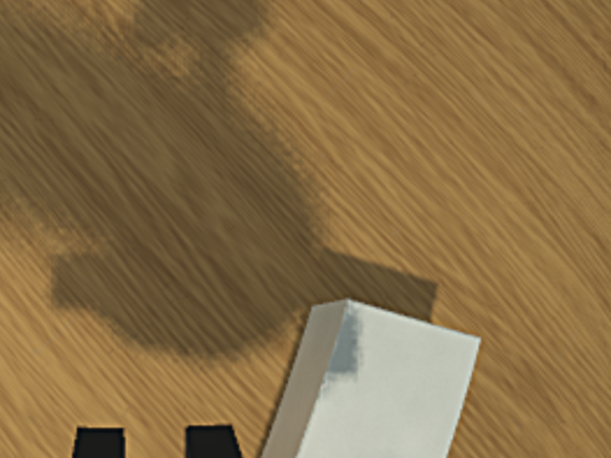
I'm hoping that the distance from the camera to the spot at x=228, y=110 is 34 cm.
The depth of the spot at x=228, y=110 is 28.8 cm.
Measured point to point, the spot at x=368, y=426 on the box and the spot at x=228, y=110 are 16.5 cm apart.
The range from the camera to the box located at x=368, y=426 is 21.5 cm.
